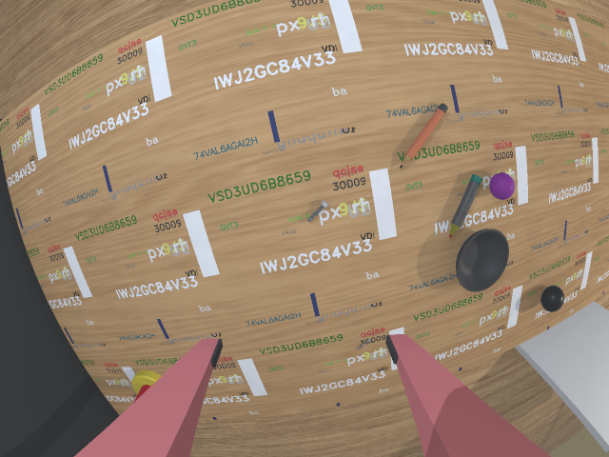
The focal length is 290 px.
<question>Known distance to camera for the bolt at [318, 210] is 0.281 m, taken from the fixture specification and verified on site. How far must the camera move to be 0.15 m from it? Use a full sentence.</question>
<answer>That comes to 0.131 m.</answer>
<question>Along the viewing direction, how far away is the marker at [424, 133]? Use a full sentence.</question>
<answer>The range from the camera to the marker at [424, 133] is 0.26 m.</answer>
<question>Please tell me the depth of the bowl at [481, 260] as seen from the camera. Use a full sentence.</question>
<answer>The depth of the bowl at [481, 260] is 0.308 m.</answer>
